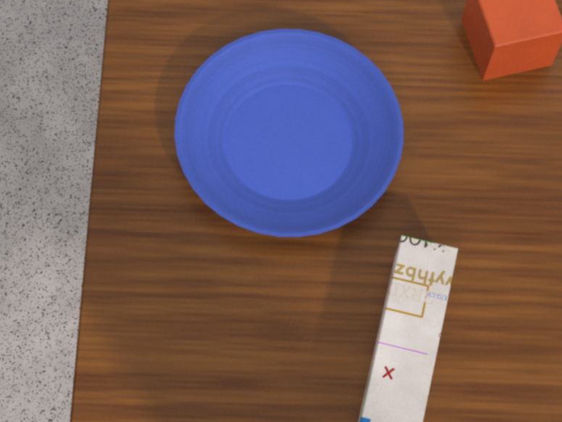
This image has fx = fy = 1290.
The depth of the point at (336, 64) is 94.7 cm.
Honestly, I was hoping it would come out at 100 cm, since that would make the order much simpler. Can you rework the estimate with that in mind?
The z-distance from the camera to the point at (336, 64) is 94.7 cm.
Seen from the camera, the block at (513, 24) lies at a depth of 91.9 cm.
